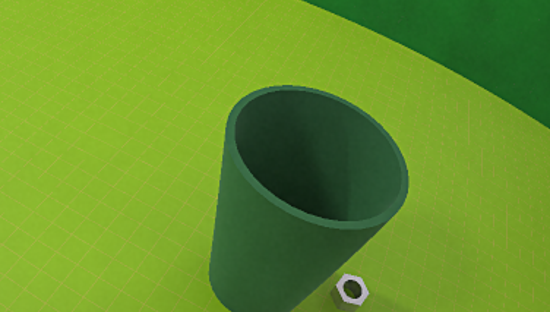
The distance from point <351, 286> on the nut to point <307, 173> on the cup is 6.7 centimetres.
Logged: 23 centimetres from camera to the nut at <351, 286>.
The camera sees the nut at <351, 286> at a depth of 23 centimetres.
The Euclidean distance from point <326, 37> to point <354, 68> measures 4.5 centimetres.
